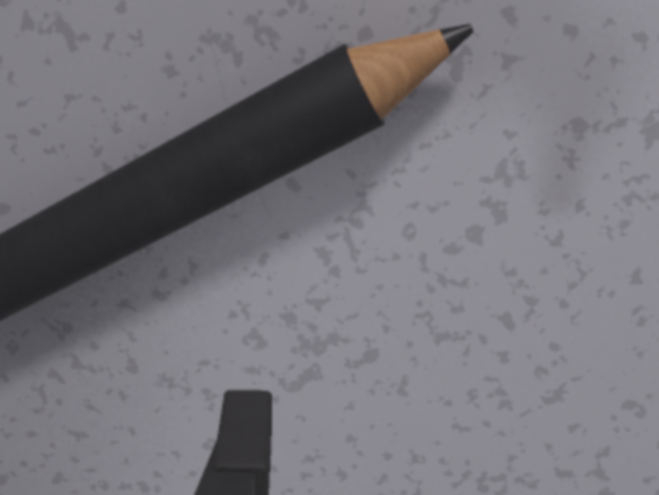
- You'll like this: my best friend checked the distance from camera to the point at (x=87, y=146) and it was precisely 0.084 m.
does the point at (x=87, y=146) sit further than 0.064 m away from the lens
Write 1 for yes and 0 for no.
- 1
